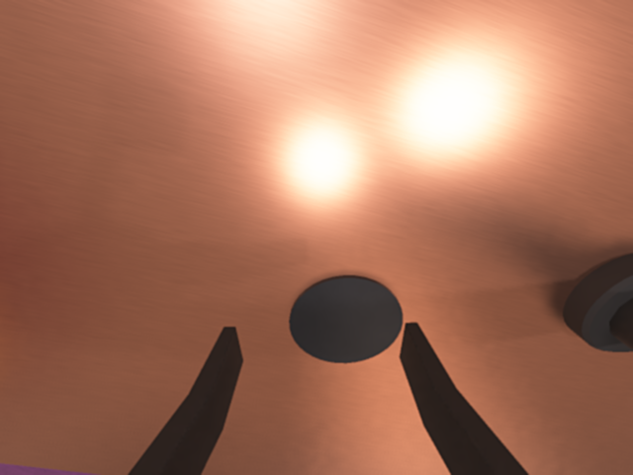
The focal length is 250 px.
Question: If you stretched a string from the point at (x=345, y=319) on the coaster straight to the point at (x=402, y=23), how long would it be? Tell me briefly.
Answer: It comes to 0.2 m.

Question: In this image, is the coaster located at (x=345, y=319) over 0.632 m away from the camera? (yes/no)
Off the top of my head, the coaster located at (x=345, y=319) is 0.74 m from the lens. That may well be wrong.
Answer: no

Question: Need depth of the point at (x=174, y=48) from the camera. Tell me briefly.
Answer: Roughly 0.132 m from the viewpoint.

